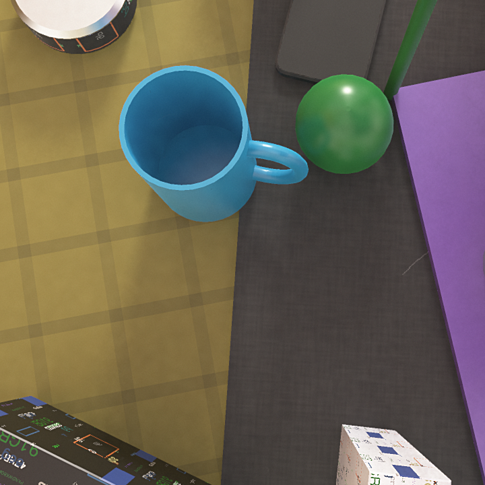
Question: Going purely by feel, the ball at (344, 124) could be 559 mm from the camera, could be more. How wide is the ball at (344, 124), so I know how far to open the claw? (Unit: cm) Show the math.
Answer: Depth ≈ 45.6 cm
Edges: (296, 123), (393, 123)
Span in the image = 393 - 296 = 97 px
Focal length ≈ 690 px
Actual span = depth * span in the image / focal length = 45.6 * 97 / 690 = 6.4 cm
